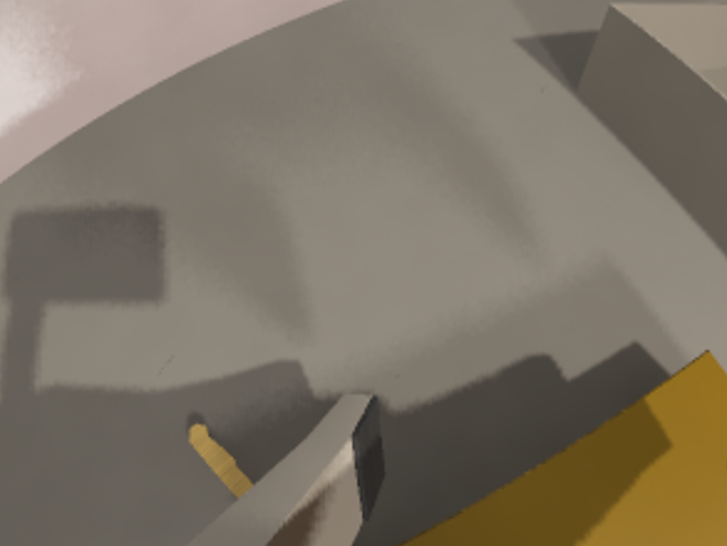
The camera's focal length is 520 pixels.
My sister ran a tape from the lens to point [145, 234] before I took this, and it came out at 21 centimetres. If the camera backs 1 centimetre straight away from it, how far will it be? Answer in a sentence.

It works out to 22 centimetres.

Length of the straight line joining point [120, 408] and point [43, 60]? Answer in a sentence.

It comes to 31.6 centimetres.

